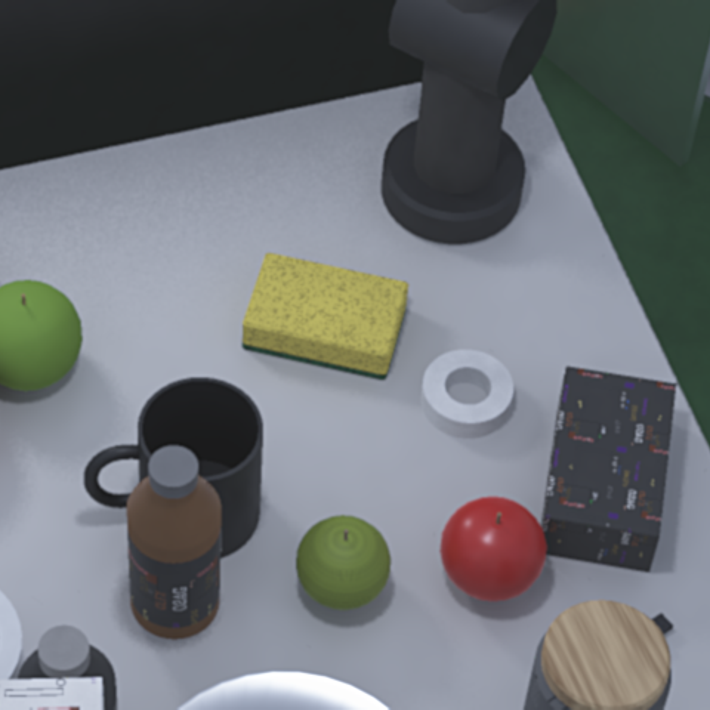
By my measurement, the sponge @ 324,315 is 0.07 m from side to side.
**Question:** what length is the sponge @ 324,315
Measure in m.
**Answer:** 0.1 m.

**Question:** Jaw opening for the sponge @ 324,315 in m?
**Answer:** 0.07 m.

